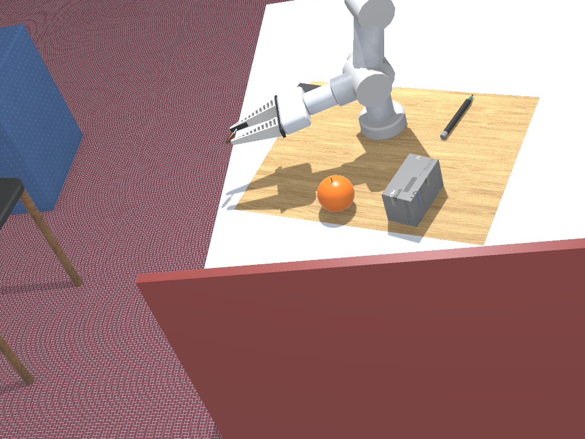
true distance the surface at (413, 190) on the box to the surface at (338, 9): 81 cm
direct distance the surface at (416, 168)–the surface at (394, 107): 25 cm
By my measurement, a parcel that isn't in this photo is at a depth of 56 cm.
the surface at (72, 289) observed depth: 308 cm
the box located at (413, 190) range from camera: 183 cm
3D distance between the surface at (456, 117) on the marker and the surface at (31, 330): 162 cm
